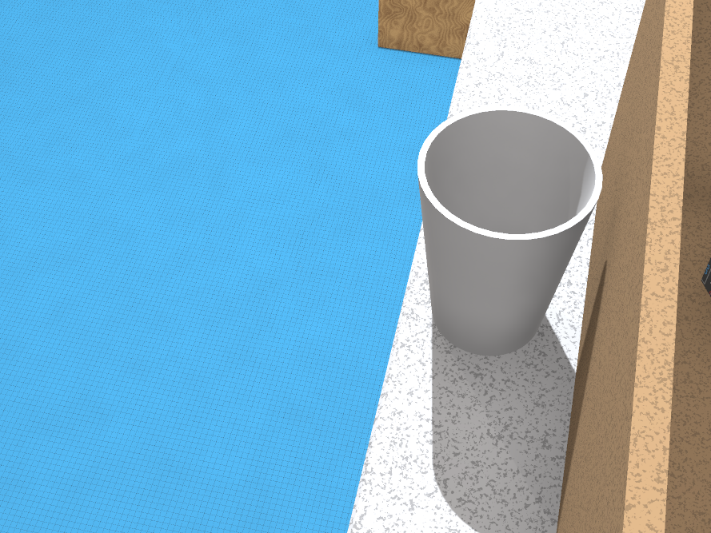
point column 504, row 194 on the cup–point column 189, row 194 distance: 136 cm
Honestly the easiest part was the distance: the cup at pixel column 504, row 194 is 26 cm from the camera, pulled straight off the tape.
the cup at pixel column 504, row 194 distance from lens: 26 cm
